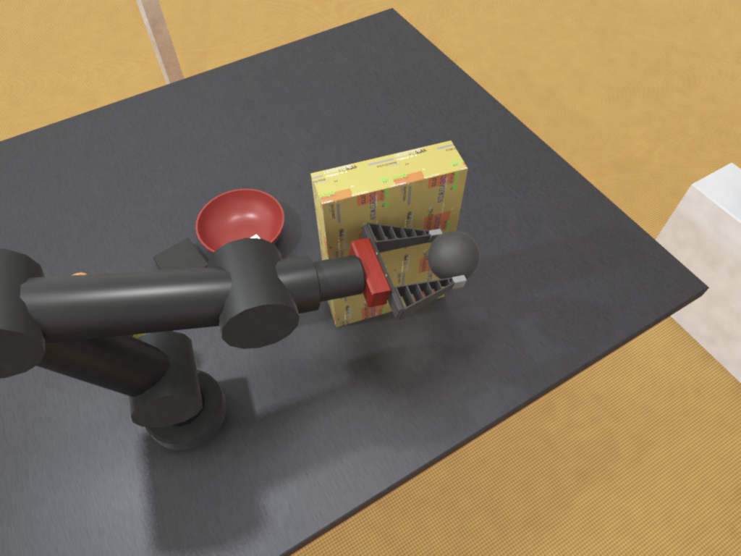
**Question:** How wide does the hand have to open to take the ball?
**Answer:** About 2.5 inches

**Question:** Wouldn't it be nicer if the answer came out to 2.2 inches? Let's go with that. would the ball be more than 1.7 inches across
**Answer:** Yes

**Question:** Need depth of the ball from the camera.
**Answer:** About 27.2 inches

